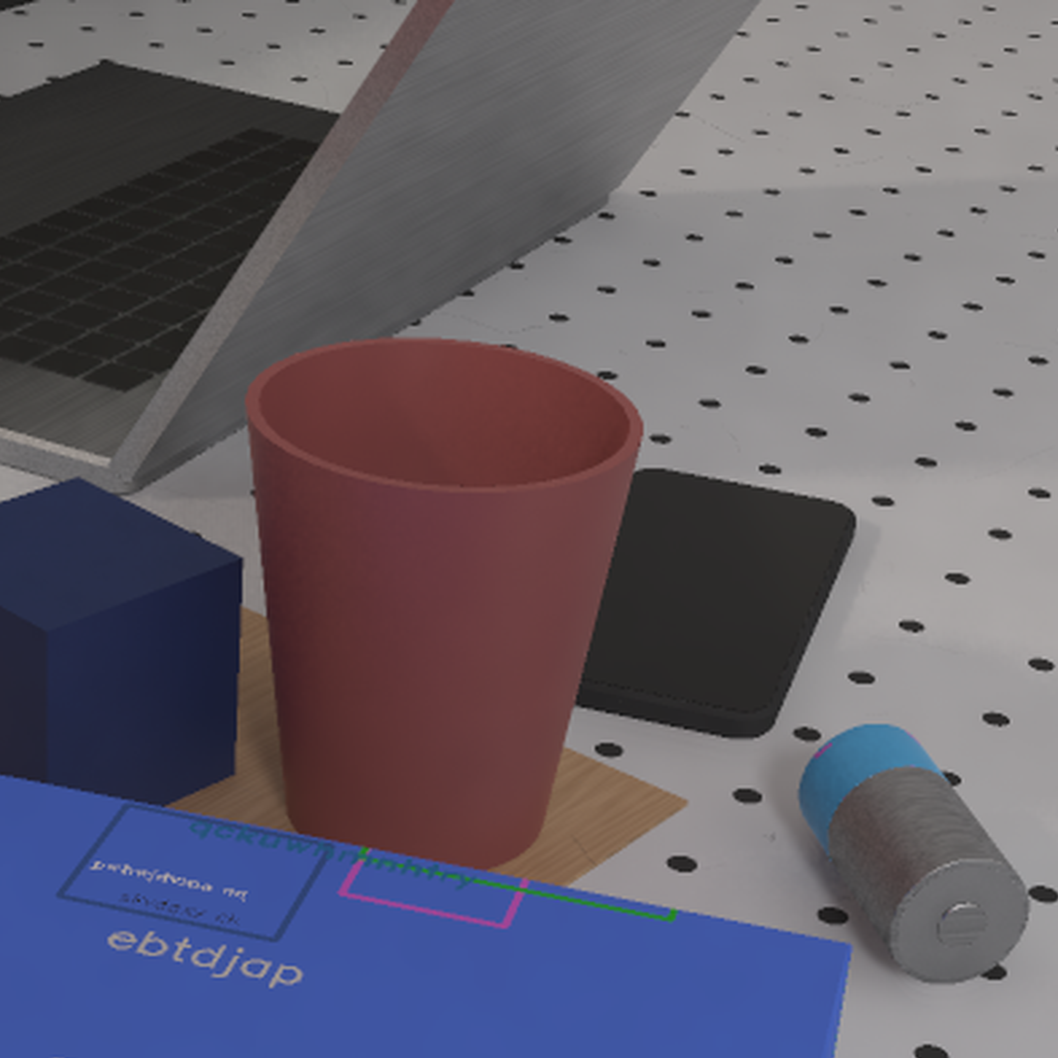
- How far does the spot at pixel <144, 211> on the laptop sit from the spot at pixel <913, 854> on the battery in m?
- 0.495 meters
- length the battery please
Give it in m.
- 0.067 meters
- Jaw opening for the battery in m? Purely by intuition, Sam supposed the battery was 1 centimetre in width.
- 0.032 meters
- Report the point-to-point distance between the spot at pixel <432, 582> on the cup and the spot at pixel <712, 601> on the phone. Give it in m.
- 0.186 meters
